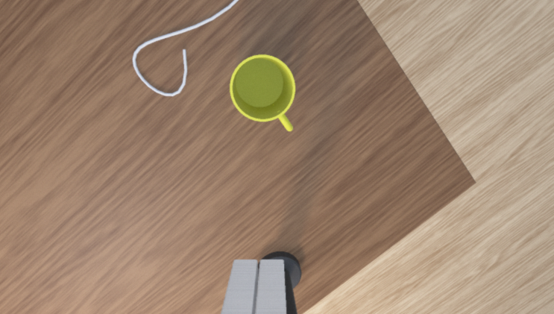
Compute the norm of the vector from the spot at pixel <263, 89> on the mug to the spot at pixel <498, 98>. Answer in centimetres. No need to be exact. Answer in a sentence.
A string stretched from the spot at pixel <263, 89> on the mug to the spot at pixel <498, 98> would measure 135 cm.
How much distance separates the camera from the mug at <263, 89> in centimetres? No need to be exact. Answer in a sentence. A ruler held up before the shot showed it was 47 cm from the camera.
The distance from the camera to the mug at <263, 89> is 47 cm.
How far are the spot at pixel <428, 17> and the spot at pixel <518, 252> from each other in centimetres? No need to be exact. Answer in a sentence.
The straight-line distance between the spot at pixel <428, 17> and the spot at pixel <518, 252> is 139 cm.
